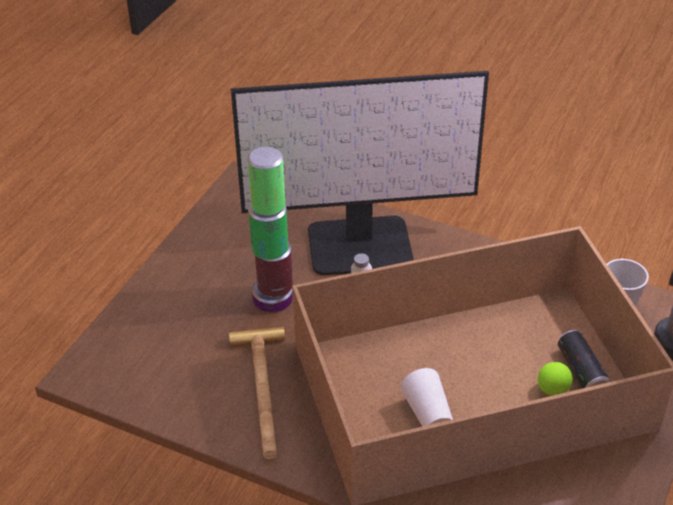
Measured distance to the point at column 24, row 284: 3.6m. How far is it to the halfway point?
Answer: 1.8m
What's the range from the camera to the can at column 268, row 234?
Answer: 2.25m
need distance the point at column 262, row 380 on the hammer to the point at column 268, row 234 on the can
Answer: 0.29m
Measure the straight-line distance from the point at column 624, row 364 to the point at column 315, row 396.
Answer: 0.61m
